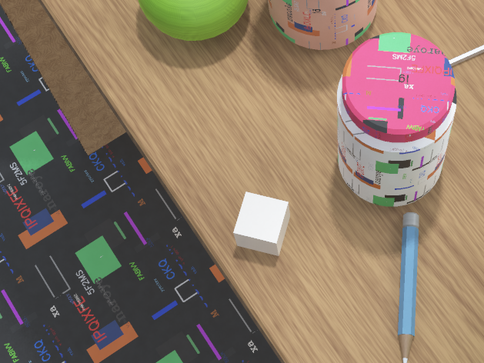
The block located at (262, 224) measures 0.028m across.
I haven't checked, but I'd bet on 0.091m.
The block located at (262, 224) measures 0.028m across.
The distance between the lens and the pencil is 0.624m.
